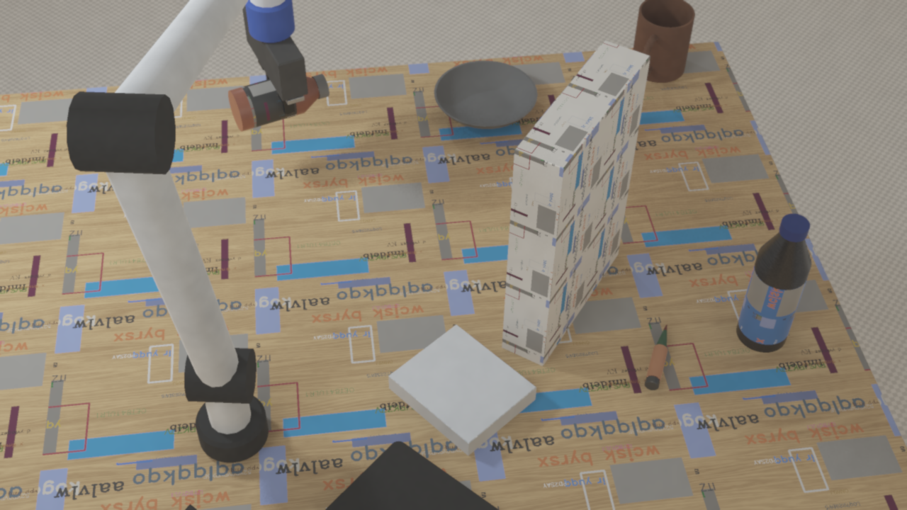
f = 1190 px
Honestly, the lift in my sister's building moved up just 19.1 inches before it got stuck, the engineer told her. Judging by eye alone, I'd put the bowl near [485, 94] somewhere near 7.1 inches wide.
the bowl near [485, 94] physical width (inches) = 5.6
